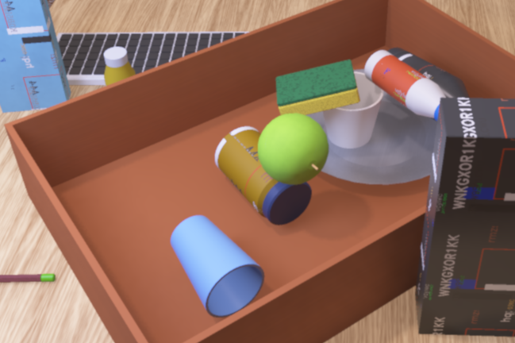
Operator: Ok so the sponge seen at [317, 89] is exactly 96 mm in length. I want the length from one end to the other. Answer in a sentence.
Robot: It's 96 mm.
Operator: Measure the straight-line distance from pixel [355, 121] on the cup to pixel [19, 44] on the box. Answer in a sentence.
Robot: I get 443 mm.
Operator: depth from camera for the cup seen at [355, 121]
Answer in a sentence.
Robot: That's 925 mm.
